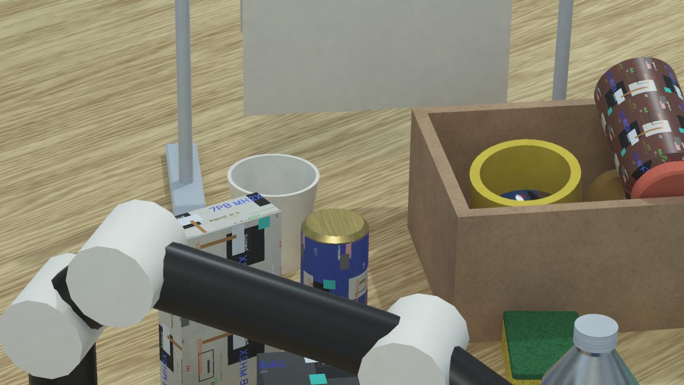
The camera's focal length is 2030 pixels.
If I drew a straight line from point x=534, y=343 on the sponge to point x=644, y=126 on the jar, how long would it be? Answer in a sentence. From point x=534, y=343 on the sponge to point x=644, y=126 on the jar it is 0.7 ft.
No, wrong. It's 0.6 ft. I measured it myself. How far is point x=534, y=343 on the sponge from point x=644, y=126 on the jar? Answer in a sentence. A straight line from point x=534, y=343 on the sponge to point x=644, y=126 on the jar would be 0.6 ft long.
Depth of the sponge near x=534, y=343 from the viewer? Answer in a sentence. The depth of the sponge near x=534, y=343 is 4.6 ft.
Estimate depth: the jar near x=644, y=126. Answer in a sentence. The jar near x=644, y=126 is at a depth of 4.8 ft.
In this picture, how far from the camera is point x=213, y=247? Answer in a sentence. The distance from the camera to point x=213, y=247 is 4.3 ft.
